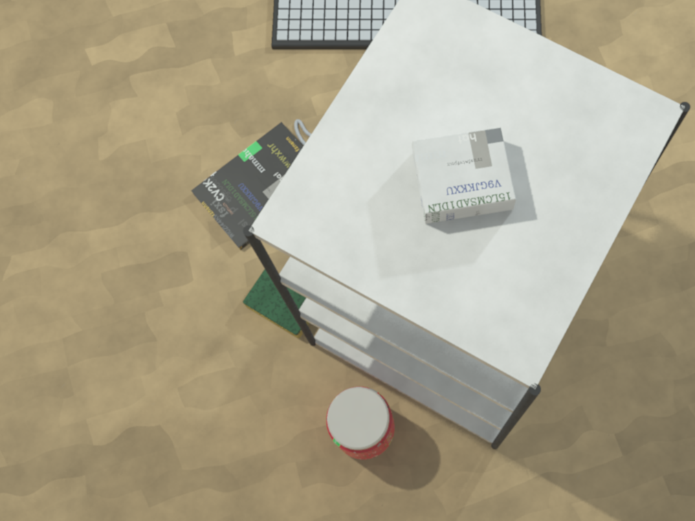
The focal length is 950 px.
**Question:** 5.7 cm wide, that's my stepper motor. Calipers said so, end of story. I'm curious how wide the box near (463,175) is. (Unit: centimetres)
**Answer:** 8 cm

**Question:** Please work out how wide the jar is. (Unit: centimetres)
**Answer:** Close to 8 cm.

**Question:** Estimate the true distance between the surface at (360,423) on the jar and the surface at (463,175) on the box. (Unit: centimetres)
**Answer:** 48 cm

